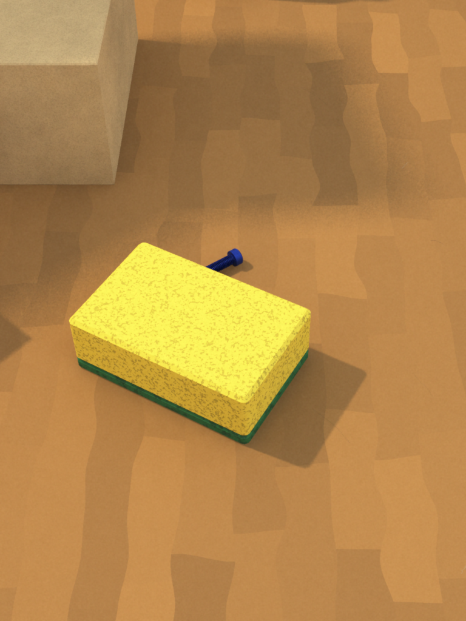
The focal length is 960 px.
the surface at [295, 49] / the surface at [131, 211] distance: 19.7 cm.
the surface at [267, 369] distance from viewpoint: 43.7 cm.
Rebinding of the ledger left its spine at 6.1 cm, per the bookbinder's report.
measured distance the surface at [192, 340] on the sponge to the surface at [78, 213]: 15.2 cm.
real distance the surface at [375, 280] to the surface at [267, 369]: 11.2 cm.
